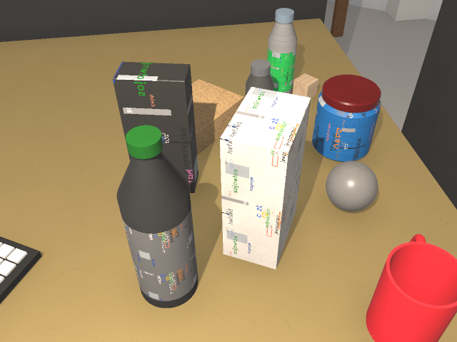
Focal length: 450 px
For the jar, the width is 8.4 cm.
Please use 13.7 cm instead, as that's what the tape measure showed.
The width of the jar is 13.7 cm.
